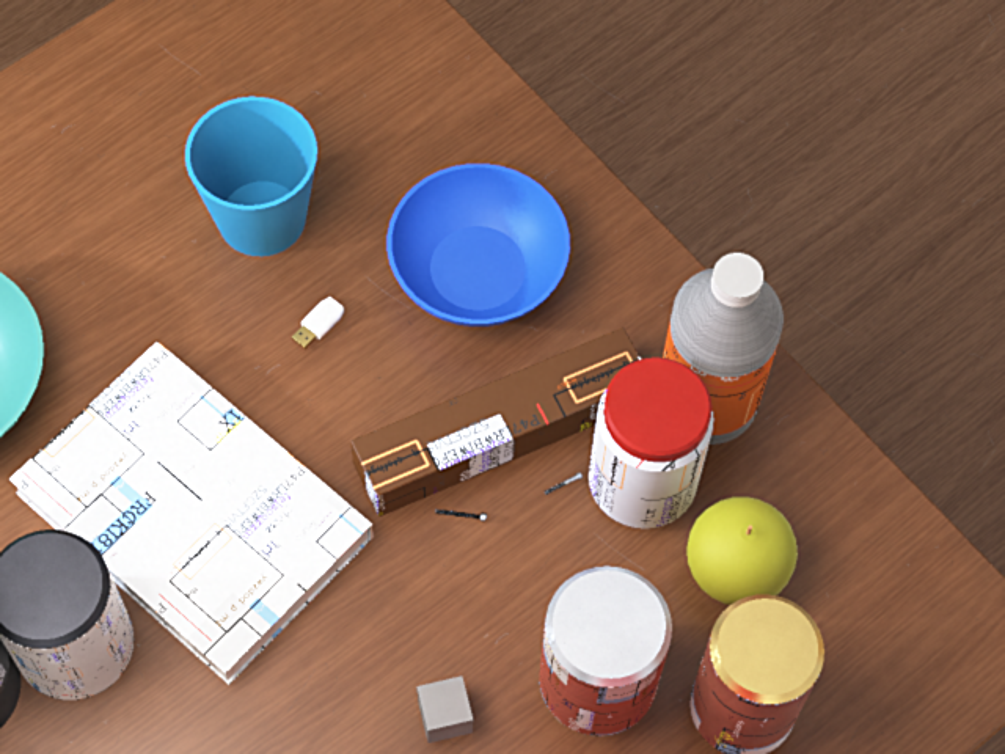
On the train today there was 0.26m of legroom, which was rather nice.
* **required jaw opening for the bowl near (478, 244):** 0.12m.
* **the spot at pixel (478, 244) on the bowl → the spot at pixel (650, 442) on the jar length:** 0.25m.
